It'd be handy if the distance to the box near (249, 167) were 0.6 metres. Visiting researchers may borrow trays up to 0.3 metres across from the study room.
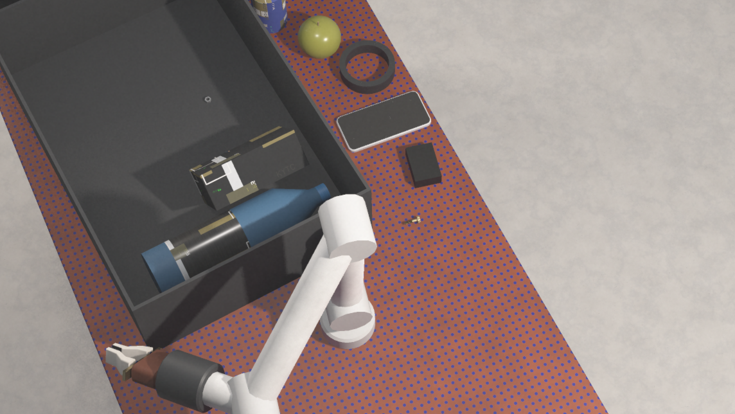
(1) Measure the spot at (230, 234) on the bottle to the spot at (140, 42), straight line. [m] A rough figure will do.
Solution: 0.5
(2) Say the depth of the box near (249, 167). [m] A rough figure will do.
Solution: 2.1
